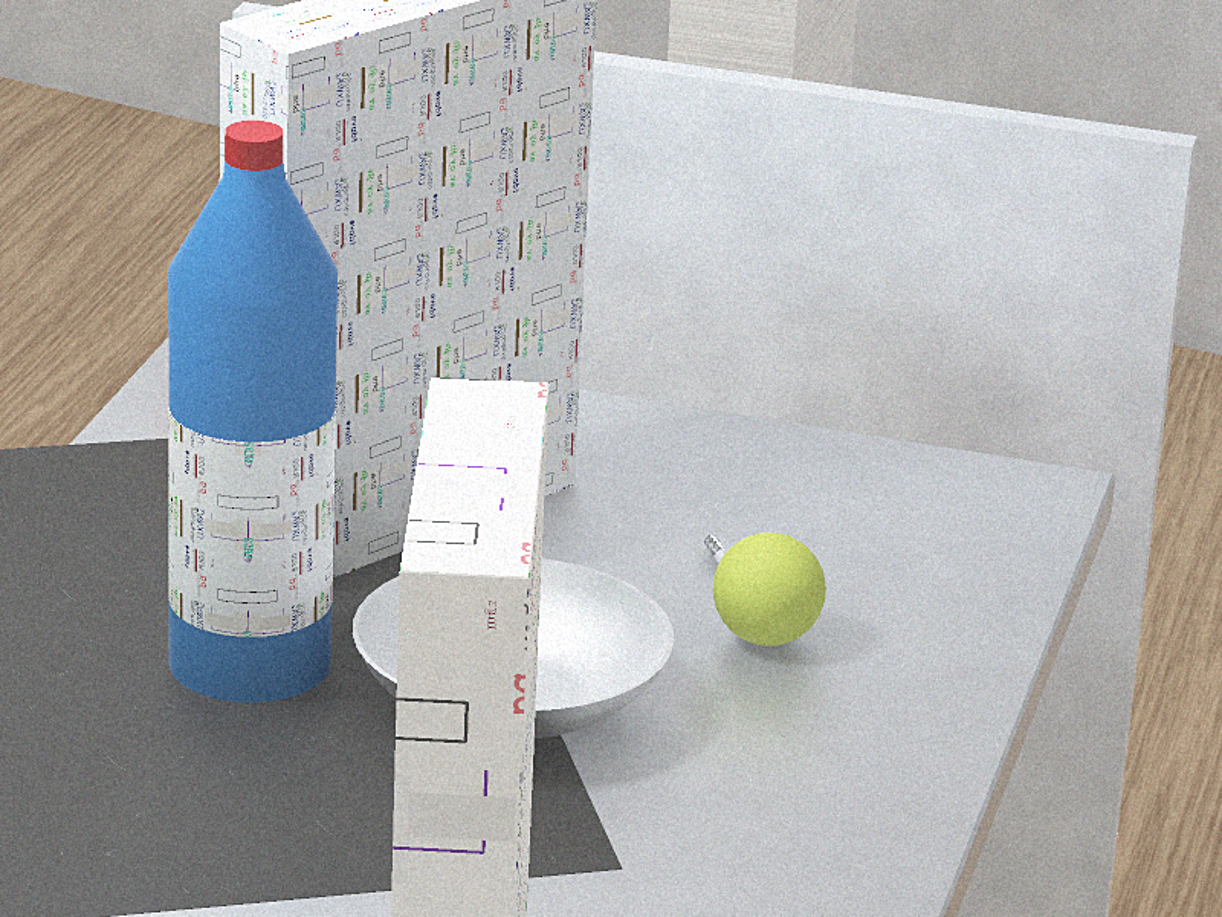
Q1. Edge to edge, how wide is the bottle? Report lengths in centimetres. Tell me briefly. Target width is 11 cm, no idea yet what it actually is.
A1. About 9 cm.

